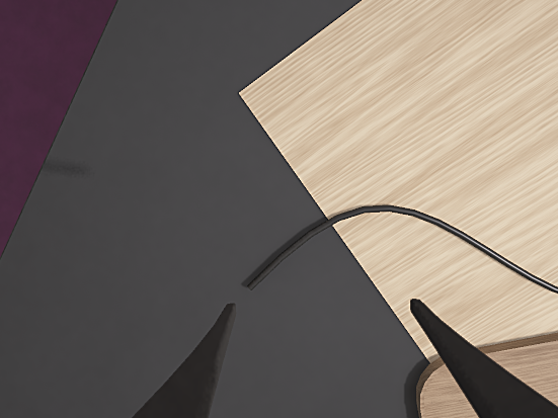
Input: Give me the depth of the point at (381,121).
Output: 29.8 cm.
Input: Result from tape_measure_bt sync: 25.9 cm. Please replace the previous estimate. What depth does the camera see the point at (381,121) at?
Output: 25.9 cm.
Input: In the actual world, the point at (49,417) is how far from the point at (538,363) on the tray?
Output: 36.3 cm.
